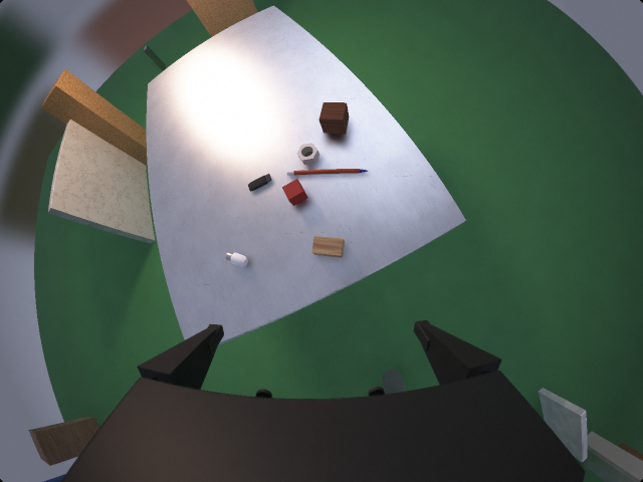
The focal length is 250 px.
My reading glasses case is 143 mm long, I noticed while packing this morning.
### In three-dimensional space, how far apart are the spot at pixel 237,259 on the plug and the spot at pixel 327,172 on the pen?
203 mm

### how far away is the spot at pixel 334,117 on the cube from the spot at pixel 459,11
2519 mm

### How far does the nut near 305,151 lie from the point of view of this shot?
415 mm

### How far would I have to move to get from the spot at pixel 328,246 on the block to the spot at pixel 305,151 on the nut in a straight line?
179 mm

